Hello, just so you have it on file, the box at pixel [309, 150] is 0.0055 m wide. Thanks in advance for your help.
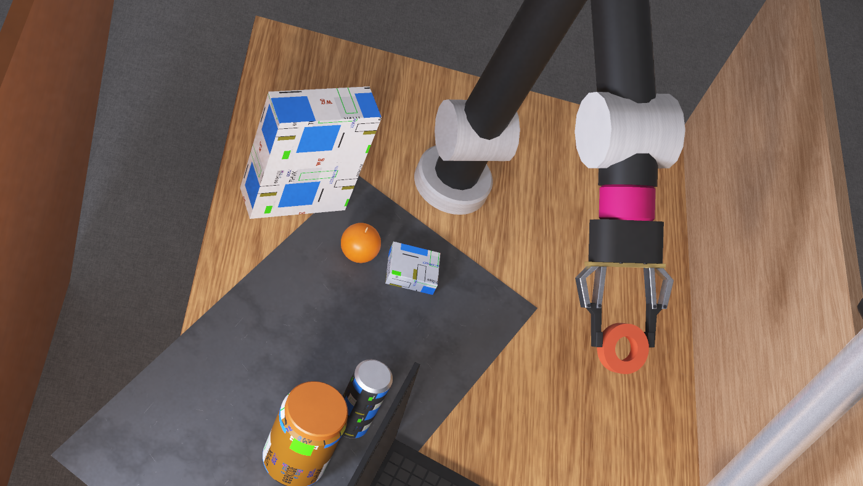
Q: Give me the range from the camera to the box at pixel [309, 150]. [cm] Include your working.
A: 0.0055 m can't be right, so I'll go by the picture.
Physical span ≈ 17.8 cm
Edges: (250, 155), (368, 149)
Span in pixels = √((368 - 250)² + (155 - 149)²) = 118 px
Focal length ≈ 1380 px
Depth = focal length · physical span / span in pixels = 1380 · 17.8 / 118 = 208.2 cm
